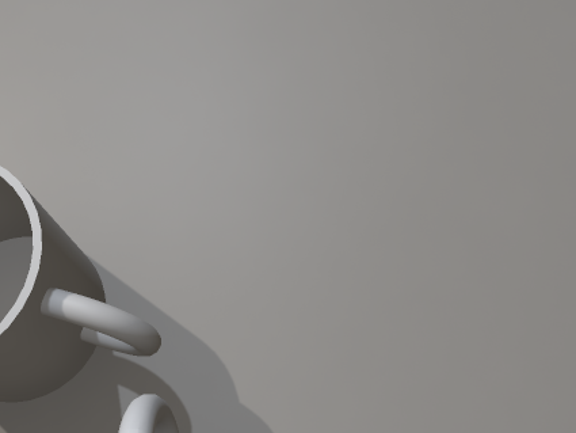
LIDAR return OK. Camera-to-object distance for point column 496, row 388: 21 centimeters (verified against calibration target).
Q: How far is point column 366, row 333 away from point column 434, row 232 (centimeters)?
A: 4.6 centimeters
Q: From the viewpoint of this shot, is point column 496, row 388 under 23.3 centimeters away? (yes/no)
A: Yes
